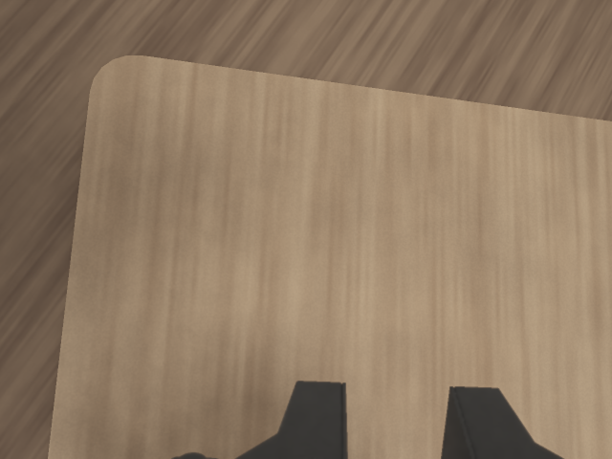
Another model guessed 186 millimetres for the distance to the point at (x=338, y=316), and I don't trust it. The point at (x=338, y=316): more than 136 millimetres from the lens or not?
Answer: yes
